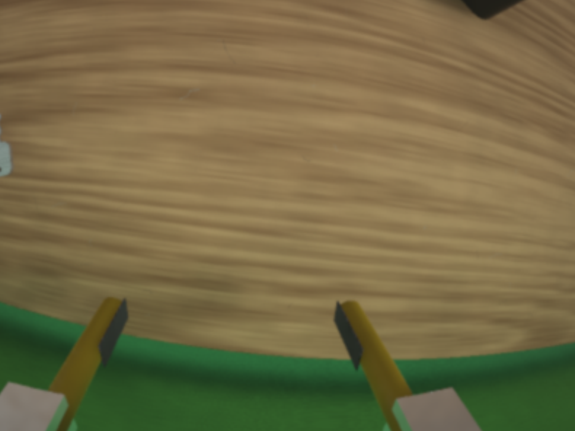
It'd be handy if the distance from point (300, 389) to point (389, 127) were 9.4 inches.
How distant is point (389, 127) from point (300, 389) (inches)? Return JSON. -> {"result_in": 7.2}
